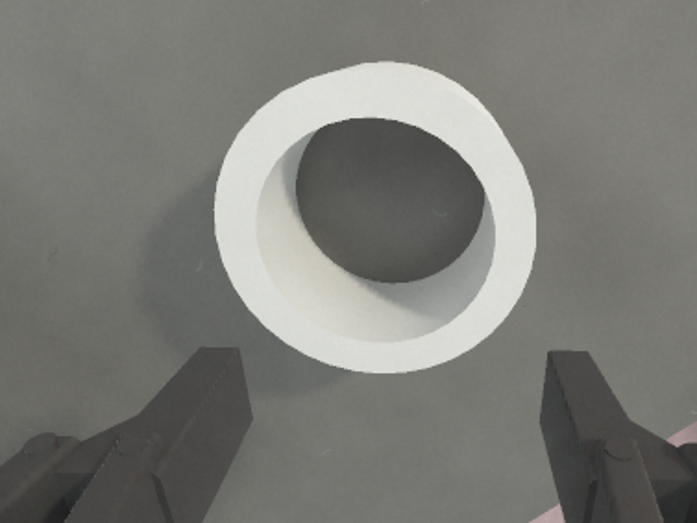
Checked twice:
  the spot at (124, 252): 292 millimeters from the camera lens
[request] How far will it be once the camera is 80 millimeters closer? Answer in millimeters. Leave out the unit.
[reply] 212
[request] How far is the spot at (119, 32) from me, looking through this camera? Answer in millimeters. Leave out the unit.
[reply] 247
